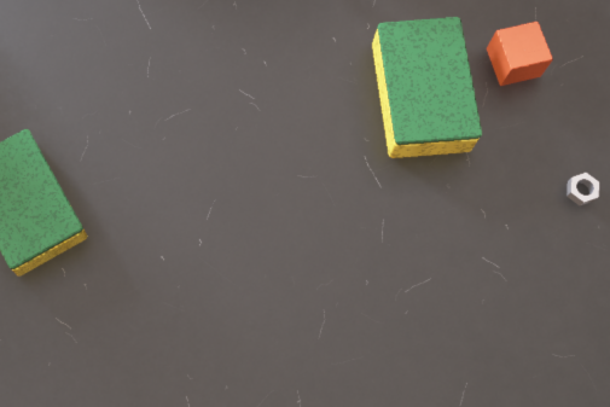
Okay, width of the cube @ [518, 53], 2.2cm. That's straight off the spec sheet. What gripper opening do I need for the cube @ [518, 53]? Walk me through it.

Physical size = 2.2 cm (your figure)
There's nothing to calculate: the width is 2.2 cm.
